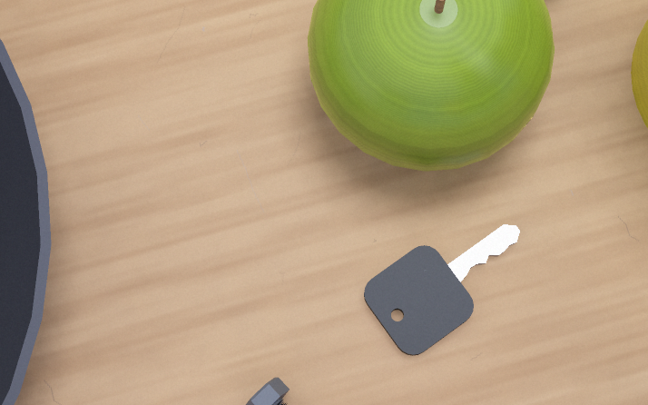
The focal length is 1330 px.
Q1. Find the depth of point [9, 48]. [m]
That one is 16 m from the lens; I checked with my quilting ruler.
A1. It looks closer to 0.435 m, so I'd double-check that 16 m.

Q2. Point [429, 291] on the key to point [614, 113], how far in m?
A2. 0.085 m

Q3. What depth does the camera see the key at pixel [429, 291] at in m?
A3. 0.414 m

